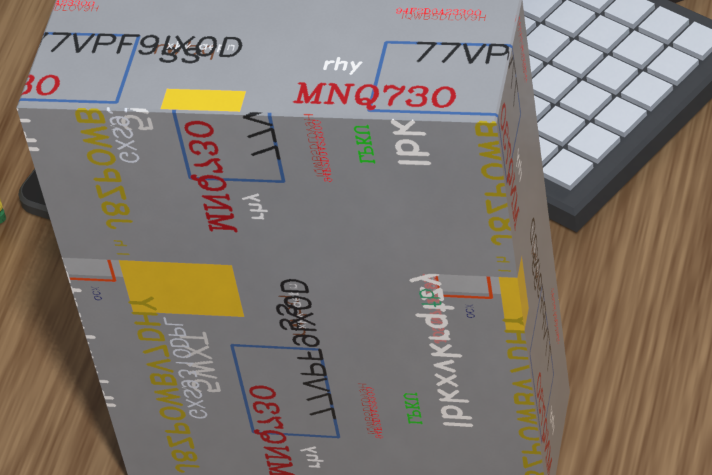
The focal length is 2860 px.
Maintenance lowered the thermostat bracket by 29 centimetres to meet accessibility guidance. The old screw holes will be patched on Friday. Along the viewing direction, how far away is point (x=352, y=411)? About 109.1 centimetres
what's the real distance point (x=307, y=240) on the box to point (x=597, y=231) About 22.7 centimetres
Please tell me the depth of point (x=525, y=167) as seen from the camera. About 102.6 centimetres
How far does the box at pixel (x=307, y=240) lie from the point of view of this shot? About 102.4 centimetres
